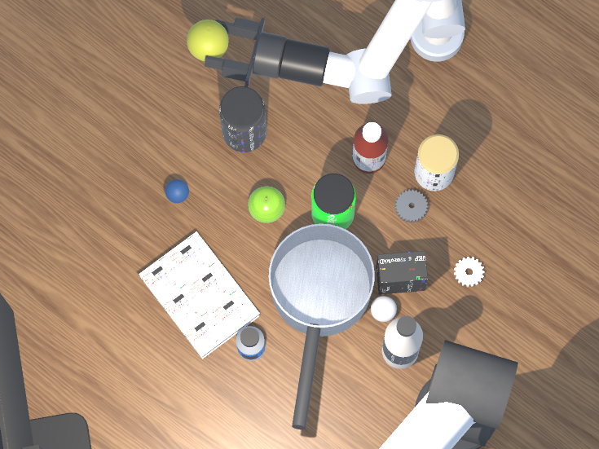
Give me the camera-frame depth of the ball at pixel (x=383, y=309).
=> 11.2 feet.
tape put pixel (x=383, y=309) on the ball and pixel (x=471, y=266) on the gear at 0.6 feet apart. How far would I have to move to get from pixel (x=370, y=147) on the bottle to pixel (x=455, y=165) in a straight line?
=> 0.5 feet.
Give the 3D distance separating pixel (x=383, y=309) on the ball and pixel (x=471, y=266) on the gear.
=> 0.6 feet.
